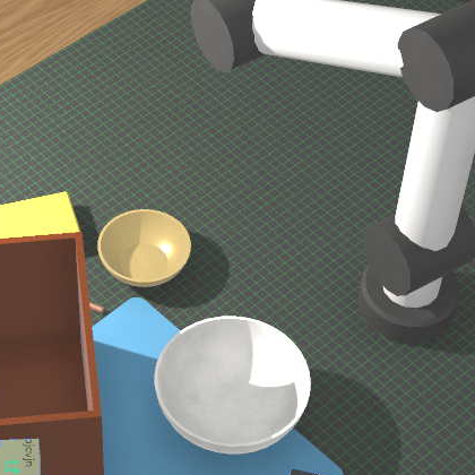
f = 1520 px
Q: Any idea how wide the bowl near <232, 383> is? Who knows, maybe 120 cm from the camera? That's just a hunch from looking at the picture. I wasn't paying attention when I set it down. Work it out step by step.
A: Distance ≈ 143.2 cm
Edges: (155, 385), (310, 385)
Size in pixels = 310 - 155 = 155 px
Actual size = distance × size in pixels / focal length = 143.2 × 155 / 1520 = 14.6 cm
